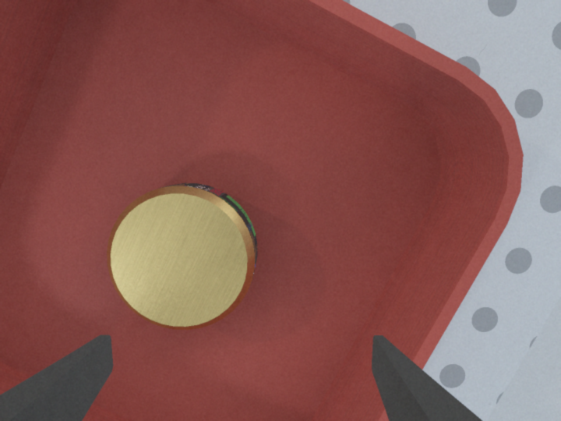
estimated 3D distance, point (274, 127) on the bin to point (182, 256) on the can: 97 millimeters
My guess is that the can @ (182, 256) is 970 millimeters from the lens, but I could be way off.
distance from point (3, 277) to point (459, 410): 281 millimeters
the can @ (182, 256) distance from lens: 212 millimeters
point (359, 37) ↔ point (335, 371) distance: 209 millimeters
